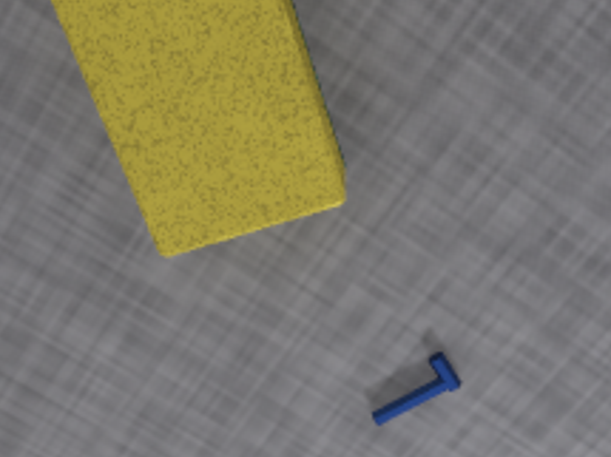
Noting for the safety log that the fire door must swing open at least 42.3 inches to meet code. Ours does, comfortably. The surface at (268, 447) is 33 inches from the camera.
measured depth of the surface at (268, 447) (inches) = 33
